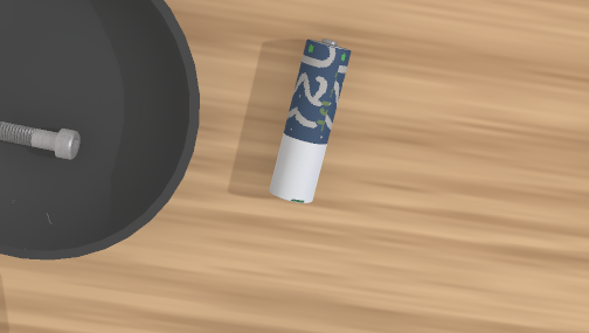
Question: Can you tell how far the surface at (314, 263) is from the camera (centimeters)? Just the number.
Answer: 25.4

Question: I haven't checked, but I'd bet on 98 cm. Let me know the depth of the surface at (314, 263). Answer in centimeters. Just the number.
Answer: 25.4

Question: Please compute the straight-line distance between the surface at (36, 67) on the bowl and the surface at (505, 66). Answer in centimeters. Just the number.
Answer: 14.9

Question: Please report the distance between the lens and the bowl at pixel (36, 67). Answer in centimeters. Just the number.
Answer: 24.3

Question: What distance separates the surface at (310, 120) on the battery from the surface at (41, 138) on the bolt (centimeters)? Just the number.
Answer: 8.4

